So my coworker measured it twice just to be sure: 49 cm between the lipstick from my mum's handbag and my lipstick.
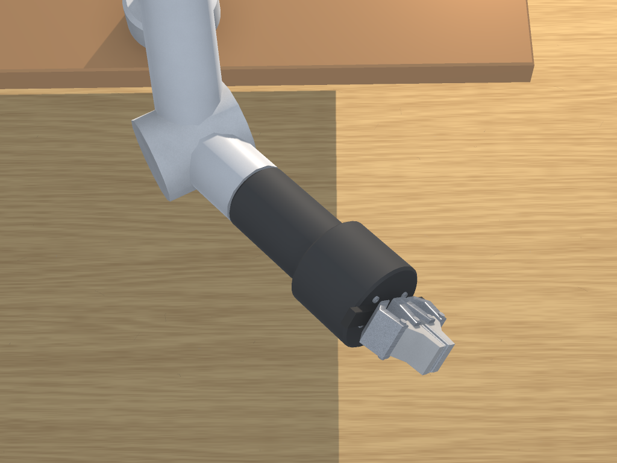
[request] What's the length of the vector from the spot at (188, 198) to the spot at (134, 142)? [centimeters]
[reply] 13.7 cm.
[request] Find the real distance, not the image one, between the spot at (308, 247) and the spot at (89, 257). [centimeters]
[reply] 101.7 cm.
